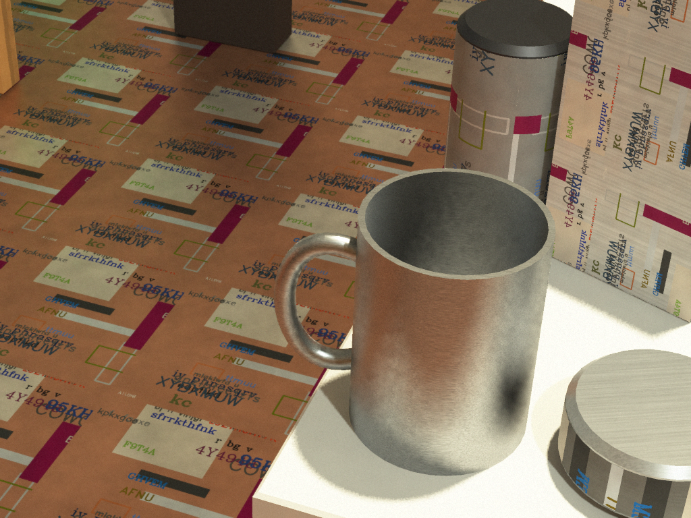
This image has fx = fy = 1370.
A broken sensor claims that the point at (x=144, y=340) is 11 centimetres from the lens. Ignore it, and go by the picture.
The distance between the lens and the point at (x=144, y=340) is 196.5 centimetres.
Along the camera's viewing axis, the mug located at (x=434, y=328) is 56.5 centimetres out.
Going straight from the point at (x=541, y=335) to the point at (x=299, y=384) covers 122.2 centimetres.
